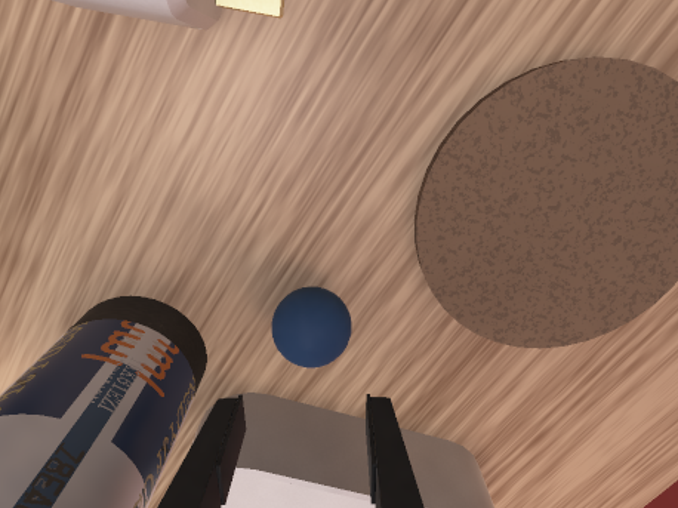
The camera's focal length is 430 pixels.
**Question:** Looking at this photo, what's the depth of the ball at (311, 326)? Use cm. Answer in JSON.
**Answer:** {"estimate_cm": 12.2}

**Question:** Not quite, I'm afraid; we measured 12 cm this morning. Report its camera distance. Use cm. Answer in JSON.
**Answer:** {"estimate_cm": 12}

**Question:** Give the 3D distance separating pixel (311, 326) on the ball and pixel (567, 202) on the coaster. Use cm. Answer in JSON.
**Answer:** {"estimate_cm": 8.4}

